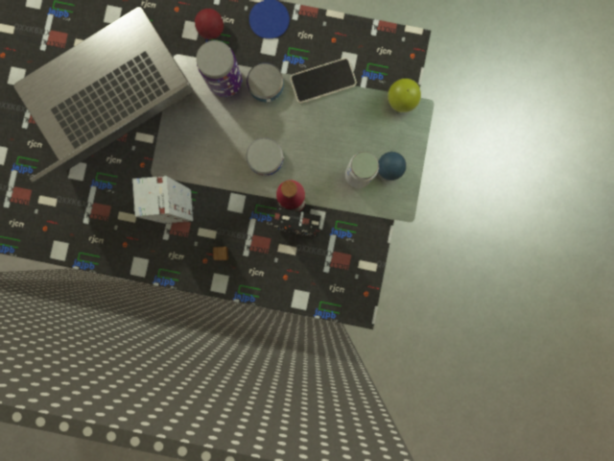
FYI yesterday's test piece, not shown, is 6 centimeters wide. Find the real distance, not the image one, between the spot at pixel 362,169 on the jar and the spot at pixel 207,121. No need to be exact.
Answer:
40 centimeters
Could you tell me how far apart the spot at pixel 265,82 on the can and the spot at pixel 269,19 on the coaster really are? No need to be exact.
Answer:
17 centimeters
